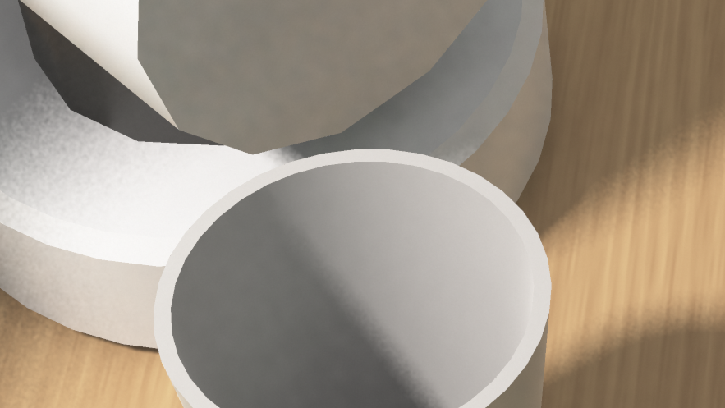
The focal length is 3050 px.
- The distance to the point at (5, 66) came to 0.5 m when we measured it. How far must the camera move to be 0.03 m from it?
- 0.47 m.
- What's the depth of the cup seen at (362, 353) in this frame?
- 0.449 m.
